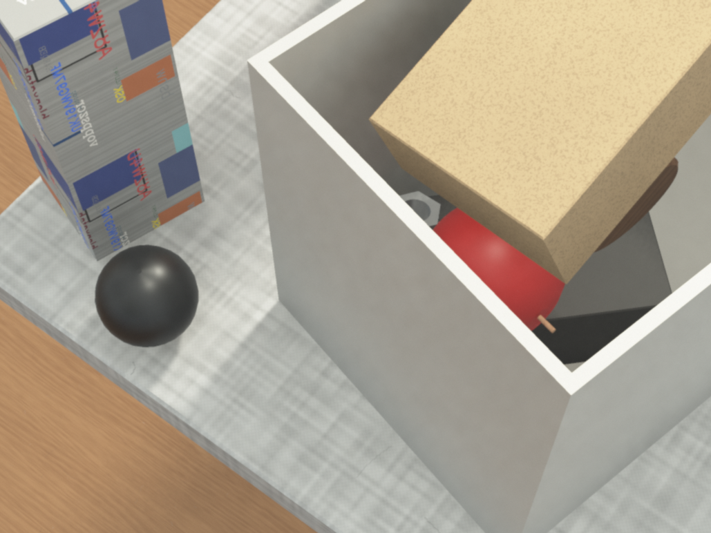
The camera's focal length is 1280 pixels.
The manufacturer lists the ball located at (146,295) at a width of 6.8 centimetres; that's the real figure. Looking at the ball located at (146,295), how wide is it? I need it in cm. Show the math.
Physical span ≈ 6.8 cm, as given
There's nothing to calculate: the width is 6.8 cm.
